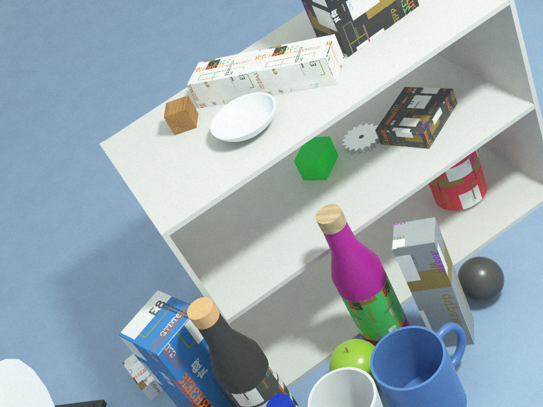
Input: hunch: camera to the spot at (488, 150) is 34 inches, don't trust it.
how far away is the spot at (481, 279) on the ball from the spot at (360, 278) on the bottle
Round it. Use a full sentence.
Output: The direct distance between the spot at (360, 278) on the bottle and the spot at (481, 279) on the ball works out to 6 inches.
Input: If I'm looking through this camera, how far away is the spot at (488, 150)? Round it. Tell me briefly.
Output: The depth of the spot at (488, 150) is 47 inches.
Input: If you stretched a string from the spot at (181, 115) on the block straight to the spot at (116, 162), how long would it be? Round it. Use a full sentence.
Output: The 3D distance between the spot at (181, 115) on the block and the spot at (116, 162) comes to 4 inches.
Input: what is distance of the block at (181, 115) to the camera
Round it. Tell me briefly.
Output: The block at (181, 115) sits 38 inches from the camera.
